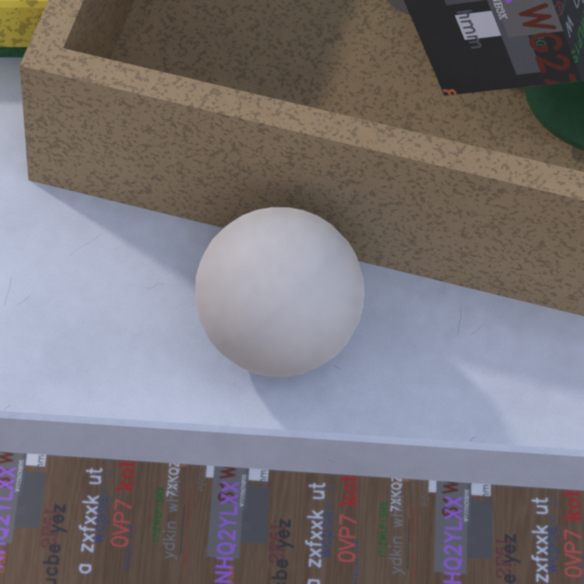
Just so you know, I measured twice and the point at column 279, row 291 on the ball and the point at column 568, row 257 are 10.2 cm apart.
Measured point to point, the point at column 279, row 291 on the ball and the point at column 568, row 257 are 10.2 cm apart.
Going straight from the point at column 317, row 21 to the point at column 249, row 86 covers 3.9 cm.
